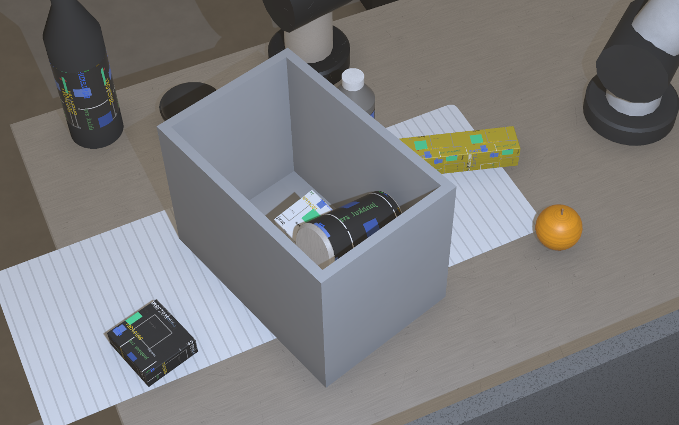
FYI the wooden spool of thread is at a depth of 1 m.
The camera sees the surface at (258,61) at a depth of 1.8 m.
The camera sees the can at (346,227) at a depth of 1.3 m.
